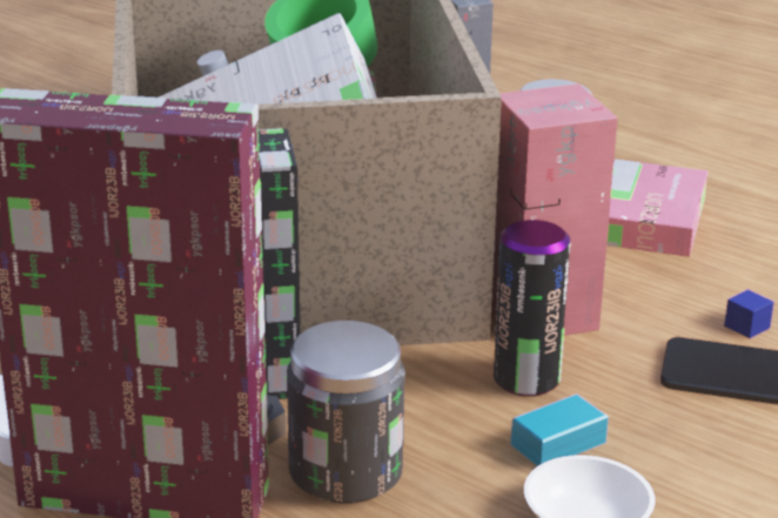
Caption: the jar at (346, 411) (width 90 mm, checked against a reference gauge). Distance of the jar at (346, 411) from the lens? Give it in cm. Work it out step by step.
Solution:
Actual size ≈ 9.0 cm (as stated)
Endpoints: (288, 412), (403, 412)
Apparent size = 403 − 288 = 115 px
Focal length ≈ 1570 px
Distance from the camera = focal length × actual size ÷ apparent size = 1570 × 9.0 ÷ 115 = 122.9 cm
